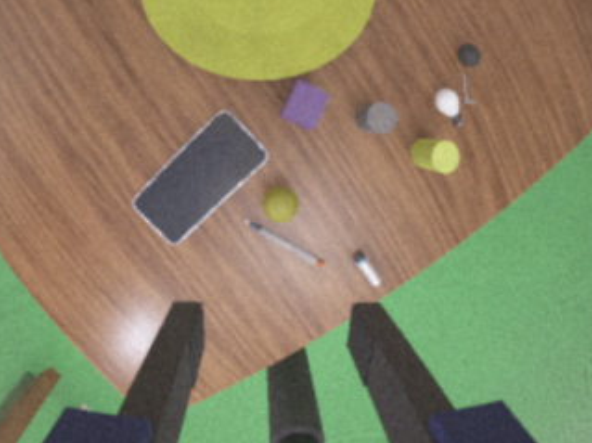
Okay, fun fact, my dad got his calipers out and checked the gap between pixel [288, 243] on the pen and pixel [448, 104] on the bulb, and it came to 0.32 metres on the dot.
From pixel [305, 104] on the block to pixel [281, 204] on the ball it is 0.135 metres.
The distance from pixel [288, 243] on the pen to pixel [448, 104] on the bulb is 0.32 metres.
